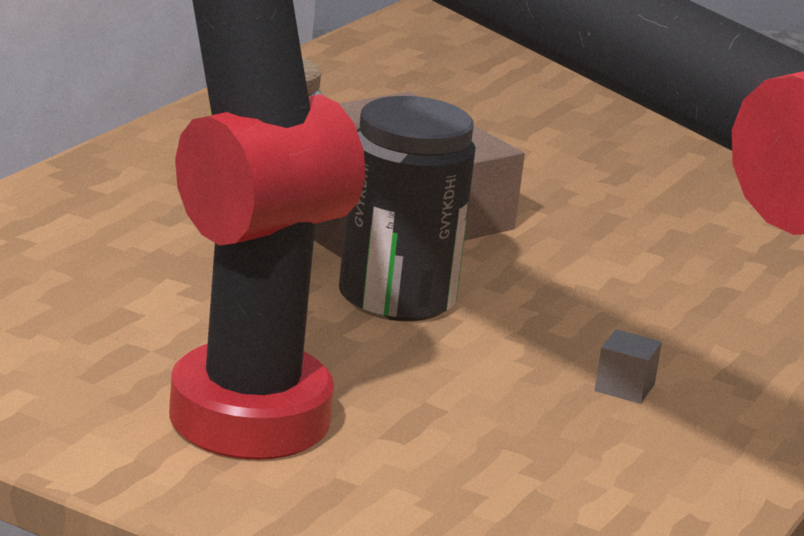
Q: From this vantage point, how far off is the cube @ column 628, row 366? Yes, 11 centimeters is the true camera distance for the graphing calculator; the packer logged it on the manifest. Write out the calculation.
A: True size ≈ 4.0 cm
Edge pixels: (599, 358), (656, 374)
Size in pixels = √((656 − 599)² + (374 − 358)²) = 59 px
Focal length ≈ 2130 px
Depth = focal length × true size / size in pixels = 2130 × 4.0 / 59 = 144.4 cm
